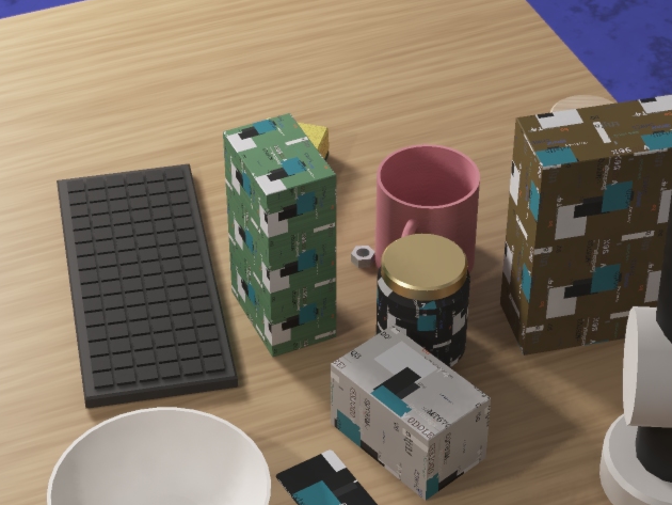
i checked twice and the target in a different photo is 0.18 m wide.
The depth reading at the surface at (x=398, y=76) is 1.8 m.
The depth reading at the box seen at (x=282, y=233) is 1.4 m.
